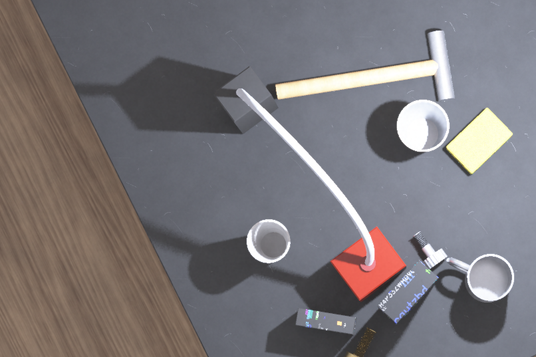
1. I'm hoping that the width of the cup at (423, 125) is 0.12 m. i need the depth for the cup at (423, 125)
The depth of the cup at (423, 125) is 2.84 m.
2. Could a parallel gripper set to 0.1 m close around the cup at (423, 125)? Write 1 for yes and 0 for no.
1
